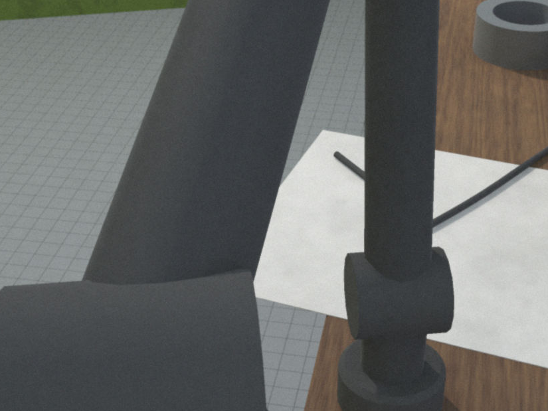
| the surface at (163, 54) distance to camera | 3228 millimetres |
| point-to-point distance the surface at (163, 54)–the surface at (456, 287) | 2522 millimetres |
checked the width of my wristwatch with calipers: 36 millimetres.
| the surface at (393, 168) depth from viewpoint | 605 millimetres |
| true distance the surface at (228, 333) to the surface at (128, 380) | 25 millimetres |
